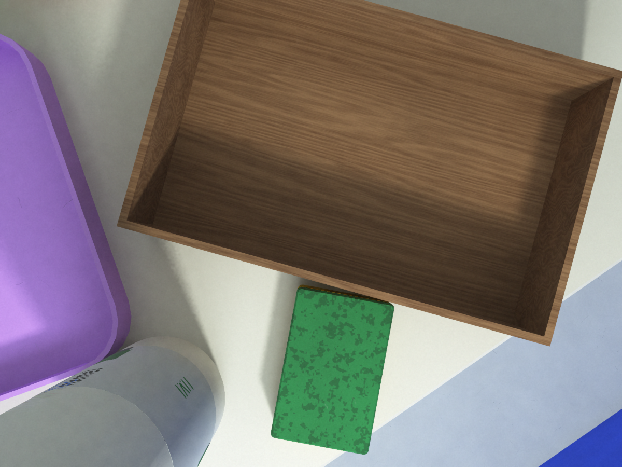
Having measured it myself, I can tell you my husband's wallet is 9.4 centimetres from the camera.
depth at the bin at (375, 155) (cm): 41.1
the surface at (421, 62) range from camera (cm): 41.2
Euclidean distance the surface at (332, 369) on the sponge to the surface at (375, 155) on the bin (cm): 13
